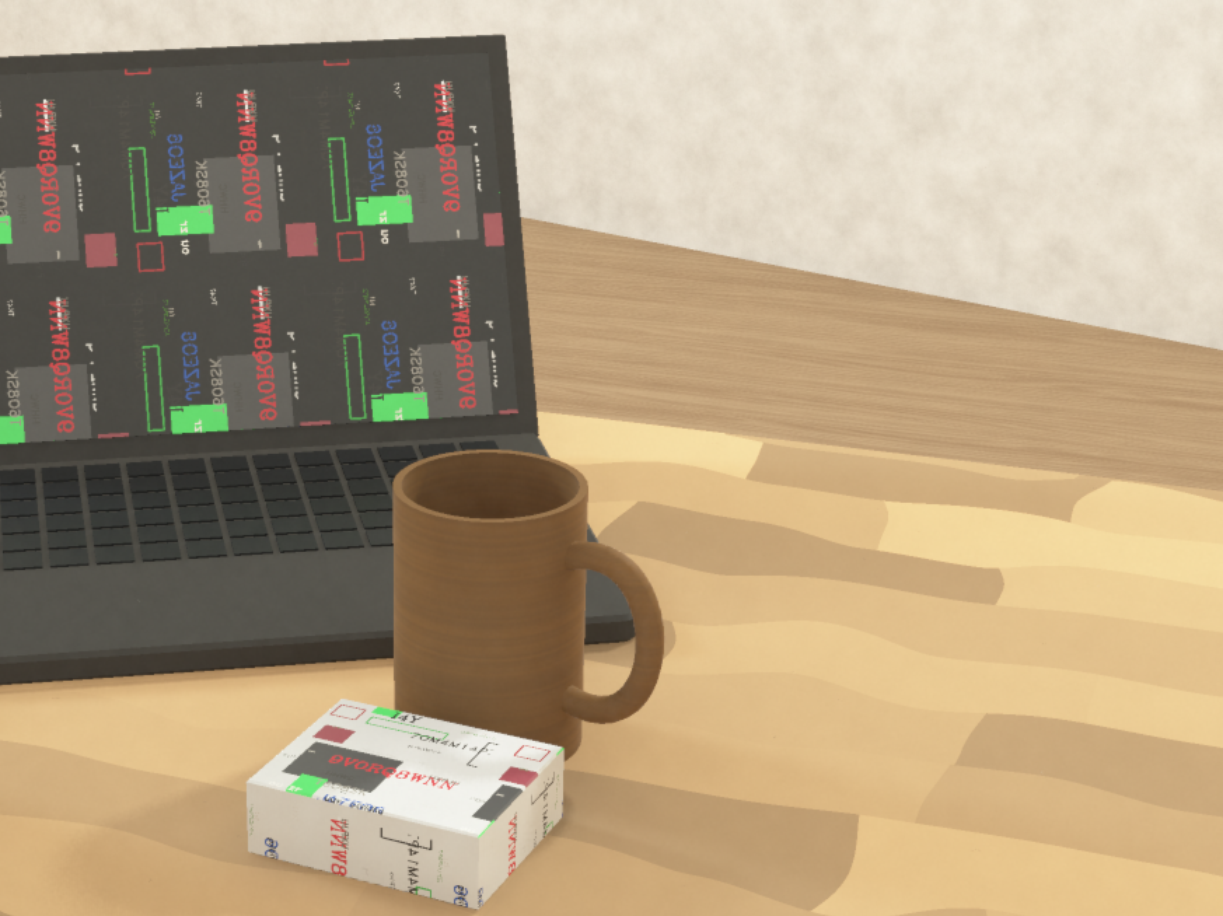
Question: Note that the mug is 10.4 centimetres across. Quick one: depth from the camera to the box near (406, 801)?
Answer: 98 centimetres

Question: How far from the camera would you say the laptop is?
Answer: 135.8 centimetres

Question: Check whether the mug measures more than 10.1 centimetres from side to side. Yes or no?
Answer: yes

